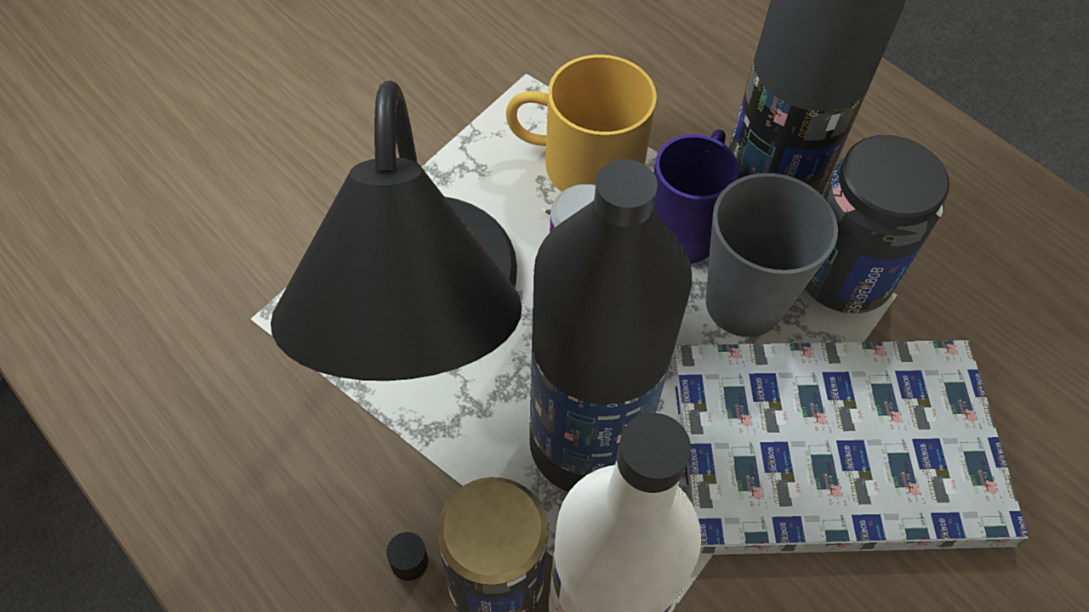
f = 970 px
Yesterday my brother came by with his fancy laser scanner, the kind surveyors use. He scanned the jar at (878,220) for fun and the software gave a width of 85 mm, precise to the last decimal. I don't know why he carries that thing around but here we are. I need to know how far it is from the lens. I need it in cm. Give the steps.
Actual span: about 8.5 cm (given)
Opposite edges: (823, 194), (917, 252)
Span in the image = sqrt((917 - 823)^2 + (252 - 194)^2) = 110 px
Depth = focal length * actual span / span in the image = 970 * 8.5 / 110 = 75.0 cm
